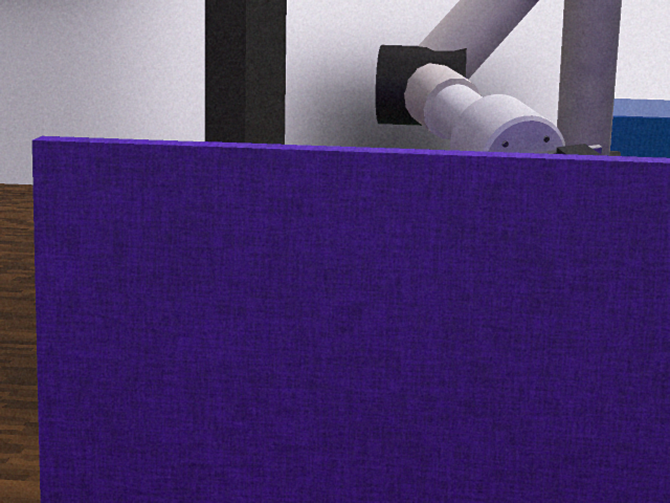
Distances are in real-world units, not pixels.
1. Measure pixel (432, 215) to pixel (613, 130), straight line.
~3708 millimetres
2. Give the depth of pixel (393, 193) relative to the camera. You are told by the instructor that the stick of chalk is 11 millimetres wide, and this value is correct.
~864 millimetres
